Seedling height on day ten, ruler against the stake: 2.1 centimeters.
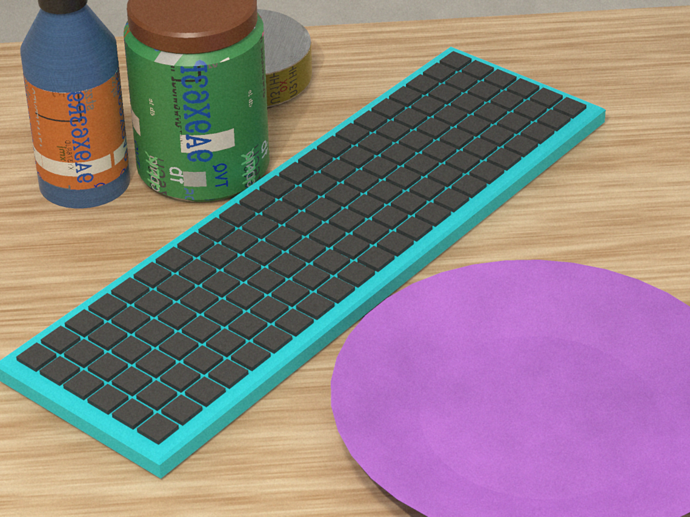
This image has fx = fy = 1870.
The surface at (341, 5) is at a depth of 273.2 centimeters.
